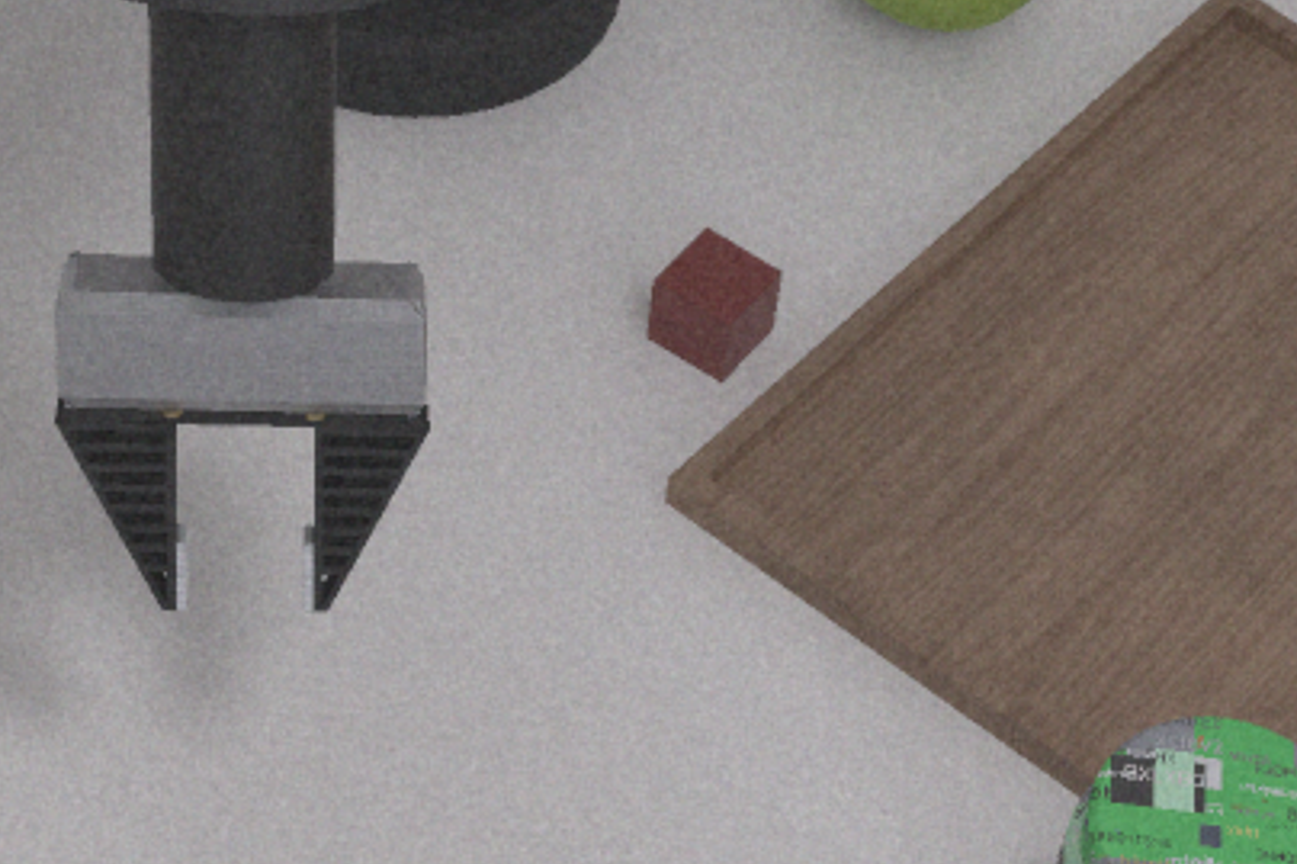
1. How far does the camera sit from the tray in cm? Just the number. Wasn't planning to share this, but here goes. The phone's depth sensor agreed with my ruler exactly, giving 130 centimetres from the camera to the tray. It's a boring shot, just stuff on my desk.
130
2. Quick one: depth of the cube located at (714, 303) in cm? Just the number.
125.6
